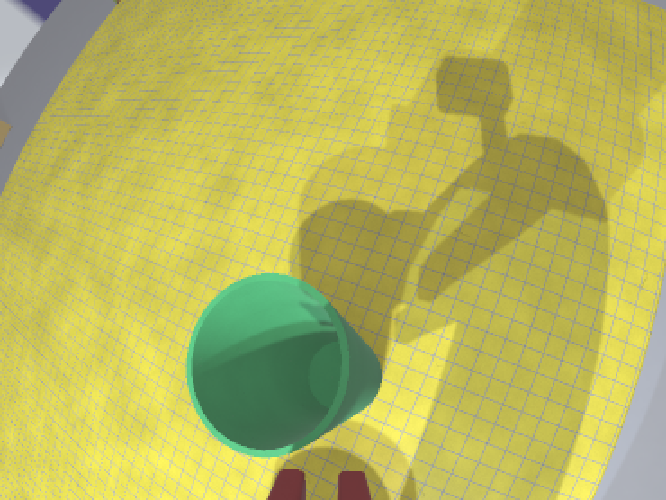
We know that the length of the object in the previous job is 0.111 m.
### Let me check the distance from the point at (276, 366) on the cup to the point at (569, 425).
Straight line: 0.181 m.

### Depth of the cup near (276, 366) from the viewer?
It's 0.226 m away.

